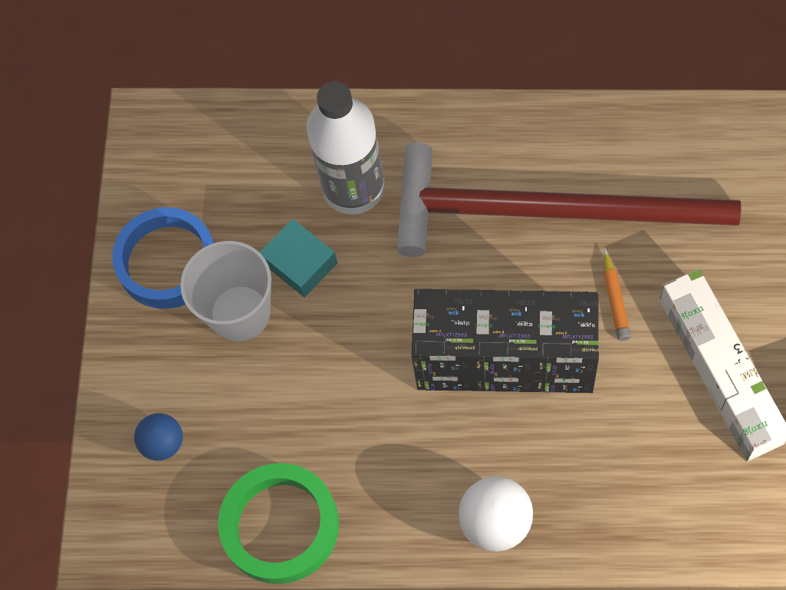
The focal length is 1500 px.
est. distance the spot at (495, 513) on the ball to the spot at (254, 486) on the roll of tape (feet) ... 0.7
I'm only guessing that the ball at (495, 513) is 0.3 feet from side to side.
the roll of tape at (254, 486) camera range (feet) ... 4.4
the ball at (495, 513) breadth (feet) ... 0.2
